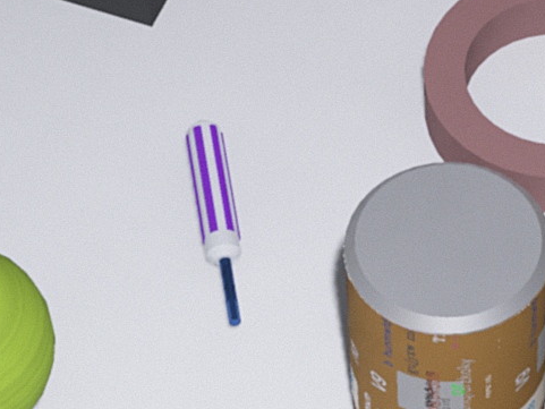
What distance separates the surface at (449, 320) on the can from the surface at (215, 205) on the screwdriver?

177 mm

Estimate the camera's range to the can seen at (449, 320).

969 mm

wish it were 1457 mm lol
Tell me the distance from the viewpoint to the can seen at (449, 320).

969 mm

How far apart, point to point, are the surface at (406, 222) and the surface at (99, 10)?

256 mm

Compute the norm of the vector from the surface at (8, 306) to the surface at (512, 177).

213 mm

